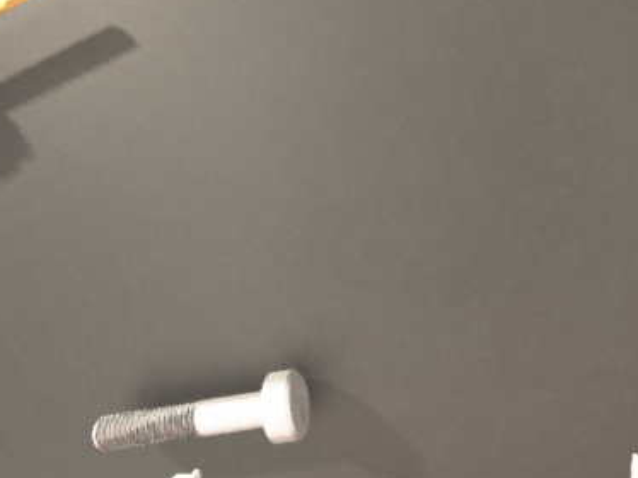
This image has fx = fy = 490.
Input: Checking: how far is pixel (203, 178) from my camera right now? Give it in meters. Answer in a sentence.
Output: It's 0.175 m away.
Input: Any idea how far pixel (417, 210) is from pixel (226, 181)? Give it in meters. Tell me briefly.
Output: Approximately 0.065 m.
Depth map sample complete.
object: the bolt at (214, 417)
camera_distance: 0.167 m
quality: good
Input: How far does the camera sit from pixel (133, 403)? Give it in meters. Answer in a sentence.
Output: It's 0.192 m away.
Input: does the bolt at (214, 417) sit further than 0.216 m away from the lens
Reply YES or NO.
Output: NO
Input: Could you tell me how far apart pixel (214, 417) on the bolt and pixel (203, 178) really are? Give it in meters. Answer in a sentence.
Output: It comes to 0.079 m.
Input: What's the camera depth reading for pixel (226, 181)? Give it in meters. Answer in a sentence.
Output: It's 0.173 m away.
